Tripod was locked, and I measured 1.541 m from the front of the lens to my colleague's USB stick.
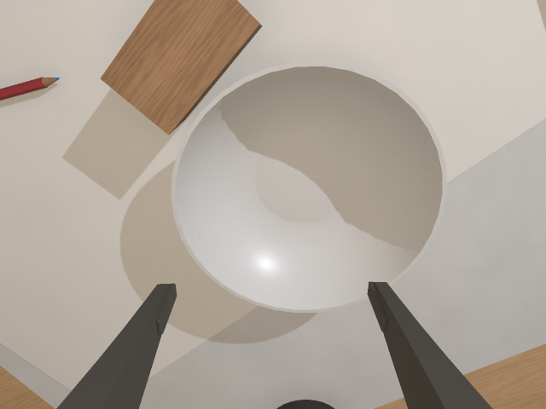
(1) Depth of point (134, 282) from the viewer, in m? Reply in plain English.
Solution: 0.36 m.
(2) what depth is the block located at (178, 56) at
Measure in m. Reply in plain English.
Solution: The block located at (178, 56) sits about 0.227 m away.
